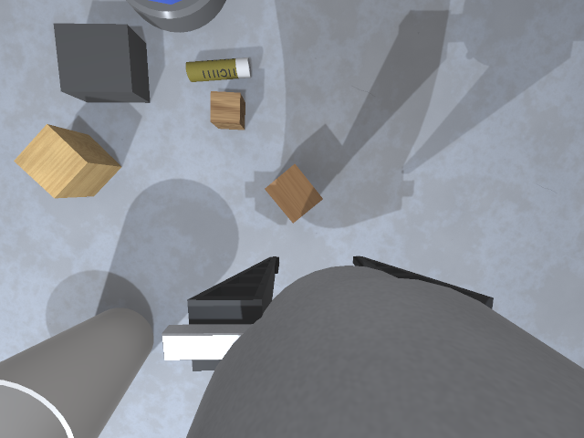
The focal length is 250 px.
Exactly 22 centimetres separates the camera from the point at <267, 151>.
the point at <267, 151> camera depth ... 22 centimetres.
